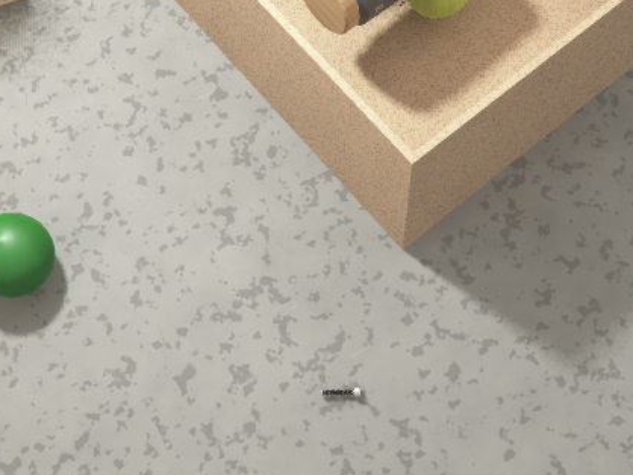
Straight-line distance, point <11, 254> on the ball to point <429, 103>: 365 mm.
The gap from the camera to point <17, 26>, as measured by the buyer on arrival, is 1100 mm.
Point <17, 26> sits 1100 mm from the camera.
